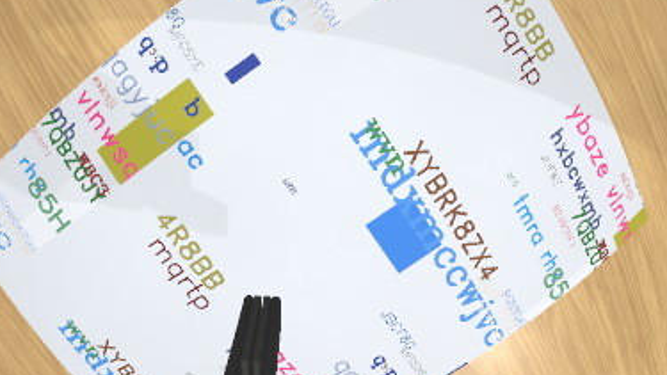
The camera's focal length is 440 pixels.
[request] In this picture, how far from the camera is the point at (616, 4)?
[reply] 0.164 meters
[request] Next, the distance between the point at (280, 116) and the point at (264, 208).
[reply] 0.038 meters
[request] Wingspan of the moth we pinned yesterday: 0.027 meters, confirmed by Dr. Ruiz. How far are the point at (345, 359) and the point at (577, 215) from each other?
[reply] 0.126 meters
